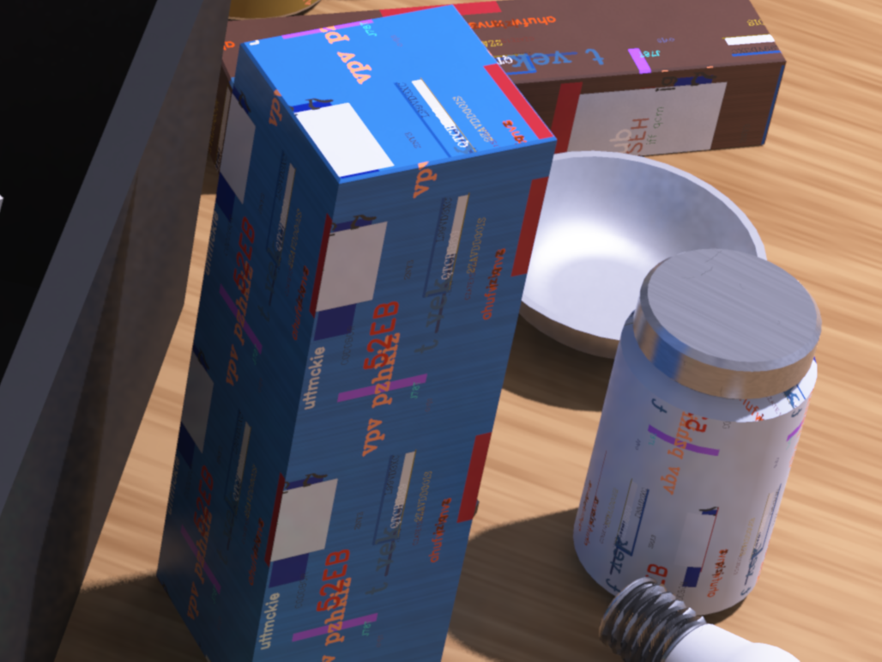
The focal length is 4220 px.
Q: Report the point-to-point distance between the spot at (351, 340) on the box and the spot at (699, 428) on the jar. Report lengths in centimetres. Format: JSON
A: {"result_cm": 14.1}
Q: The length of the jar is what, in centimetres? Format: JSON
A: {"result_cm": 10.5}
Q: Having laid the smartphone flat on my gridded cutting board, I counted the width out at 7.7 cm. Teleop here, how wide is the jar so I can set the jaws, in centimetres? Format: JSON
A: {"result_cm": 6}
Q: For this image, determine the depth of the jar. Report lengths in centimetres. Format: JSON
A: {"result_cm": 125.6}
